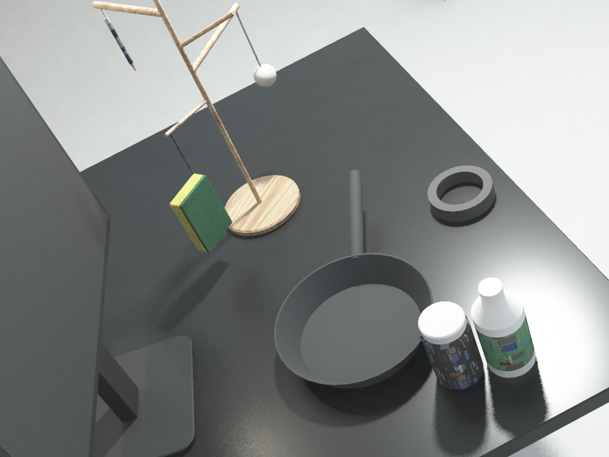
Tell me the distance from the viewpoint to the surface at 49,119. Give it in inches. 140 inches.
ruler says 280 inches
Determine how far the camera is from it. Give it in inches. 280 inches.
